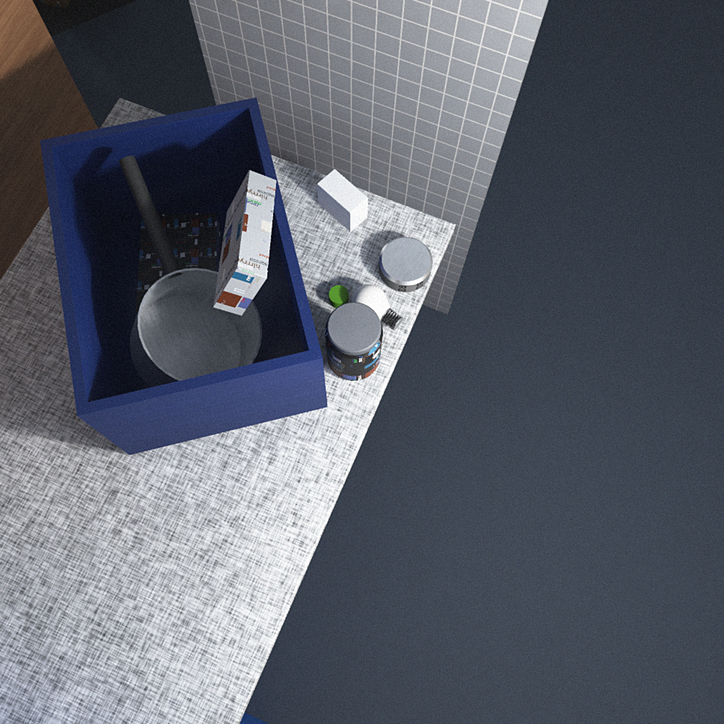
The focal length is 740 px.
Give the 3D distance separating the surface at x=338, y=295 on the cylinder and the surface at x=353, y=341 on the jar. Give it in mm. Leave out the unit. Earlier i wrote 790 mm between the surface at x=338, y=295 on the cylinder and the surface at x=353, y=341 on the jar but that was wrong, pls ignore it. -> 157
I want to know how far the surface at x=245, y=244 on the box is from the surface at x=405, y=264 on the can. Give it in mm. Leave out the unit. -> 325
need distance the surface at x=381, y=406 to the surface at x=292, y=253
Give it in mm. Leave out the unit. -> 1188
